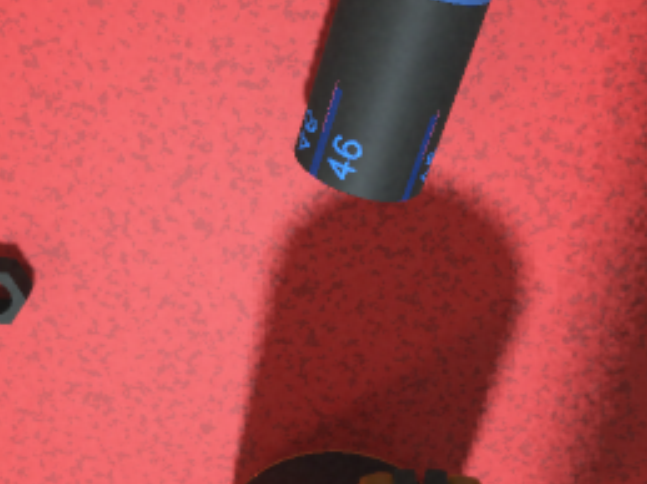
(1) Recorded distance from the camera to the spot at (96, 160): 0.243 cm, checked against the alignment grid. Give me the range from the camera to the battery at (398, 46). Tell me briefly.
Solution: 0.203 m or so.
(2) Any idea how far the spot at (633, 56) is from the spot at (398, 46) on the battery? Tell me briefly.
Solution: 0.055 m
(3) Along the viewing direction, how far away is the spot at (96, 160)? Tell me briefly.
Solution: Roughly 0.243 m. The 0.243 cm figure must have the wrong number or unit.
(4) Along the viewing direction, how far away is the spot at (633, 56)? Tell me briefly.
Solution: 0.229 m.
